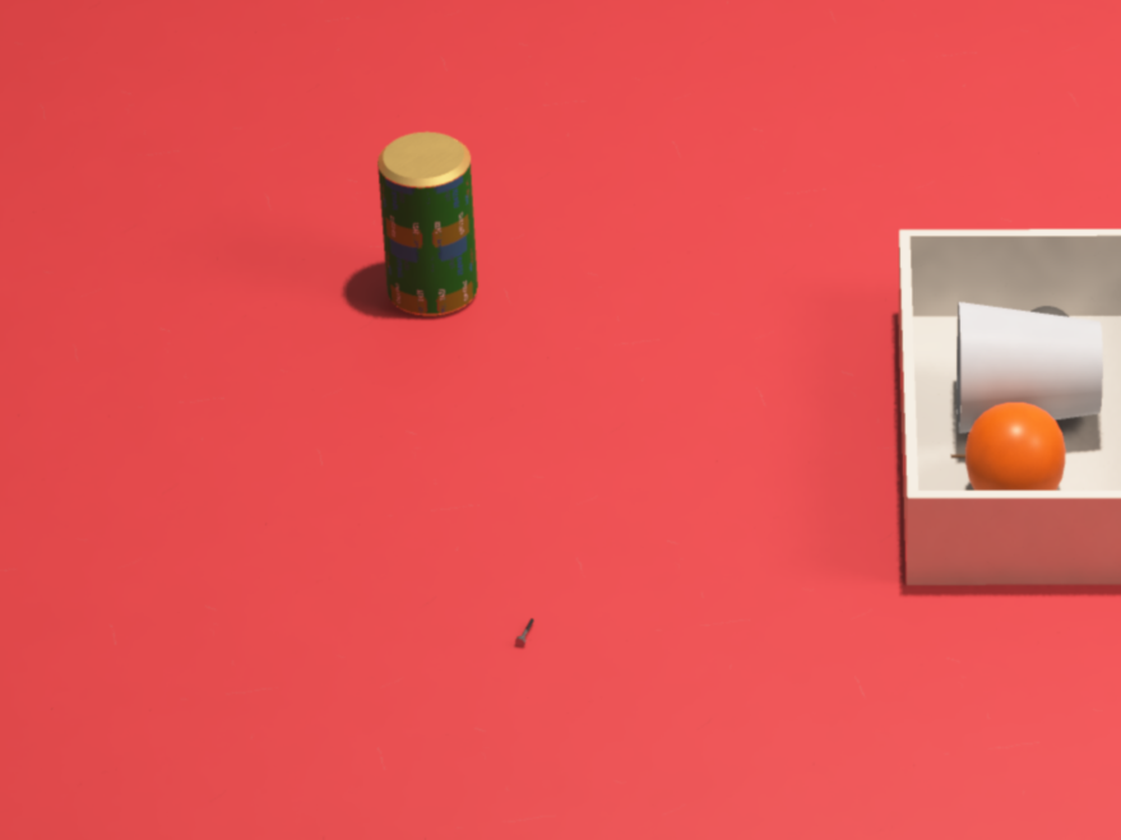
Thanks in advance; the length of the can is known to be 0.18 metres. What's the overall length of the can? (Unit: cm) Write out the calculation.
Real span ≈ 18.0 cm, as given
So the length is 18.0 cm.
